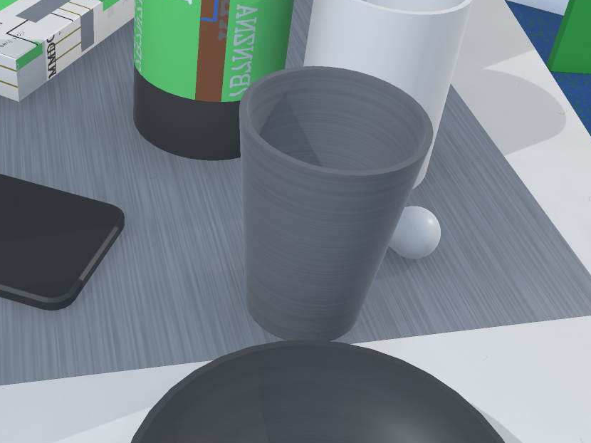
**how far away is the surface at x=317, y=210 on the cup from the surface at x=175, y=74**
0.167 meters

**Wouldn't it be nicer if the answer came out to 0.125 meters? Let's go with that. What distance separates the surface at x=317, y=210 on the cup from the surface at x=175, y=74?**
0.167 meters

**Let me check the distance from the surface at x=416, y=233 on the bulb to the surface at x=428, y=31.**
0.101 meters

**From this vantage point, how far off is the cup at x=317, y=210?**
0.348 meters

